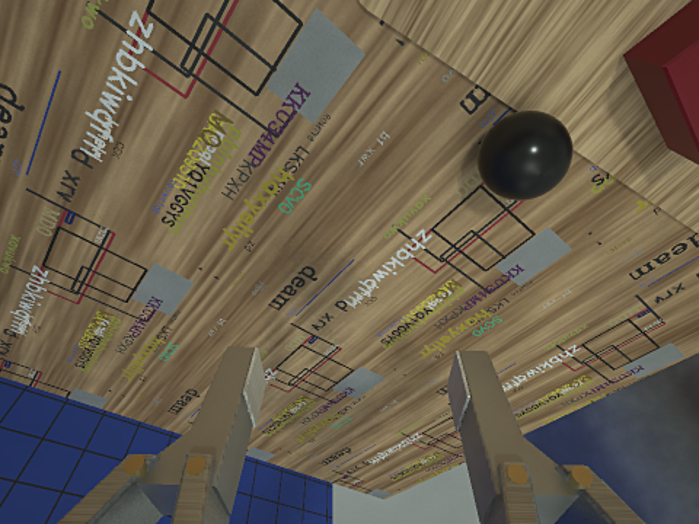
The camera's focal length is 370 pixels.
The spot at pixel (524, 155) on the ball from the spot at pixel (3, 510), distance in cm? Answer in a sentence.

A straight line from the spot at pixel (524, 155) on the ball to the spot at pixel (3, 510) would be 45.6 cm long.

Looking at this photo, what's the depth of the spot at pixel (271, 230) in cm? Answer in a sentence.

The camera is separated from the spot at pixel (271, 230) by 19.7 cm.

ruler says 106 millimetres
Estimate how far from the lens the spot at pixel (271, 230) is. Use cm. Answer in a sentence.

The depth at the spot at pixel (271, 230) is 10.6 cm.

